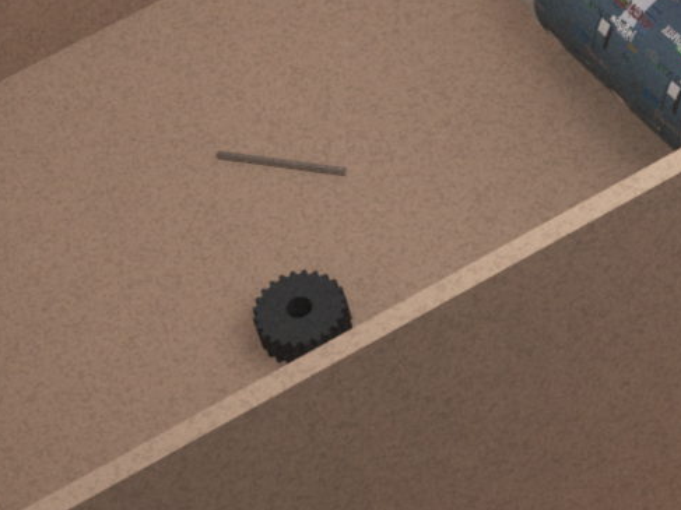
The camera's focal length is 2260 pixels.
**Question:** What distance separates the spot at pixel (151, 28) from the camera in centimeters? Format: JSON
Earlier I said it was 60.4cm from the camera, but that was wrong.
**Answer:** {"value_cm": 104.8}

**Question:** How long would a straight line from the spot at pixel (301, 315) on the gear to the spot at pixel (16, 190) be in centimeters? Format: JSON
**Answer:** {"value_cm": 15.7}

